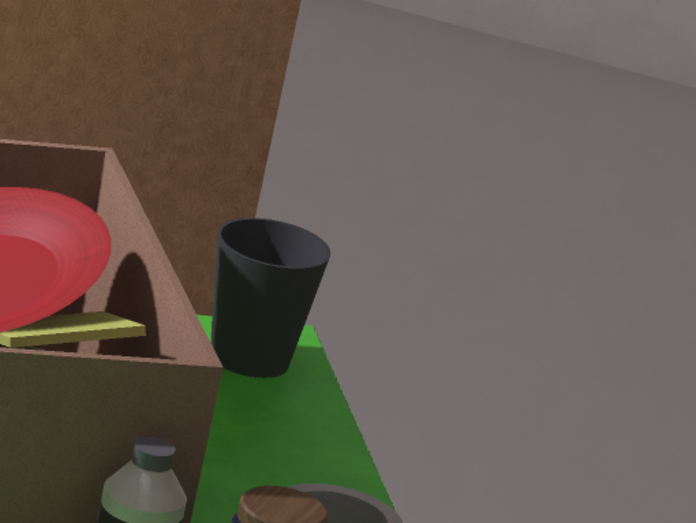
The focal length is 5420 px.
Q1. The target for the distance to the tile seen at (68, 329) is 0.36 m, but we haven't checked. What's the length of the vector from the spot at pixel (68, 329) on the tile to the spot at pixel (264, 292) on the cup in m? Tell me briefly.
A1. approx 0.31 m

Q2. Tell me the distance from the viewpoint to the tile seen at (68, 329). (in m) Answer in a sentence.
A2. The tile seen at (68, 329) sits about 3.99 m away.

